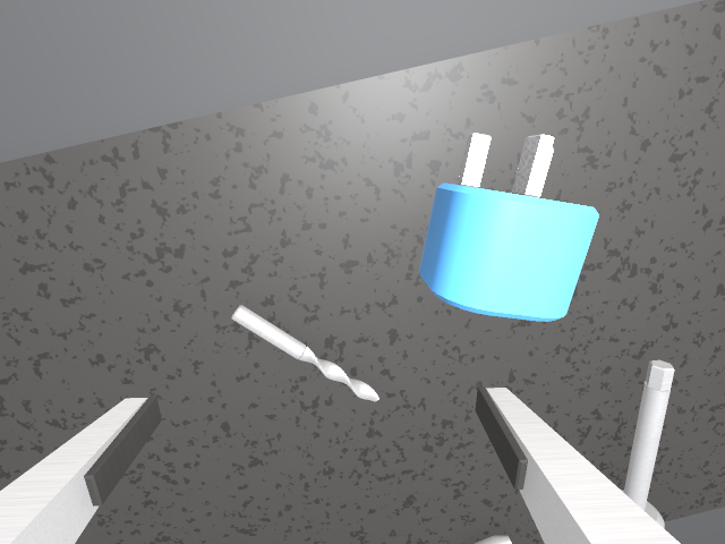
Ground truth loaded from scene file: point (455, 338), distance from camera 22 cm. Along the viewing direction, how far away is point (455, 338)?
22 cm
